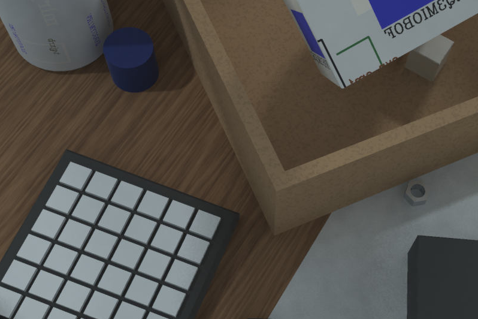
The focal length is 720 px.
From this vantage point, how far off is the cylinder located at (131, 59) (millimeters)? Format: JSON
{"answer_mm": 511}
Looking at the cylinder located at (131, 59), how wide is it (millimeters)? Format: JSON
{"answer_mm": 34}
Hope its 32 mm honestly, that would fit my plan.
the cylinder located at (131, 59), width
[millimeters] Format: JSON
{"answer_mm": 34}
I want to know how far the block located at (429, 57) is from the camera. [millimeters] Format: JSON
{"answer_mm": 539}
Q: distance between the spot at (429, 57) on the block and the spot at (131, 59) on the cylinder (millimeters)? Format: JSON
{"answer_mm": 218}
